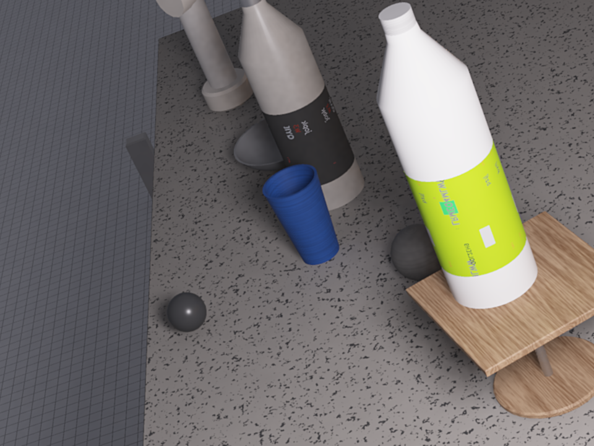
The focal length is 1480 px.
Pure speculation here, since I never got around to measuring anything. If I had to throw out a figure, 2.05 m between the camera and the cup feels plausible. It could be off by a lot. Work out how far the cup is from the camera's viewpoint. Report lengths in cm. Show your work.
Actual span ≈ 12.5 cm
Edge pixels: (285, 168), (317, 264)
Span in the image = √((317 - 285)² + (264 - 168)²) = 101 px
Depth = focal length × actual span / span in the image = 1480 × 12.5 / 101 = 183.2 cm
